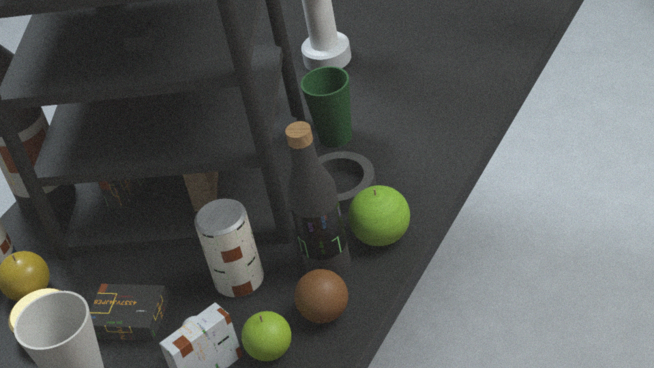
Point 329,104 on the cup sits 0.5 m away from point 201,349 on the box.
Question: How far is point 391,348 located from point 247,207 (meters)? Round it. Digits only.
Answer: 0.9

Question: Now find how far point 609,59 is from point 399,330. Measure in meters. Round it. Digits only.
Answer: 1.2

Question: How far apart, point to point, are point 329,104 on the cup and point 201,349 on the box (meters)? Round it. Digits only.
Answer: 0.5

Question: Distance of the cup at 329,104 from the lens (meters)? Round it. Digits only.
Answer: 1.8

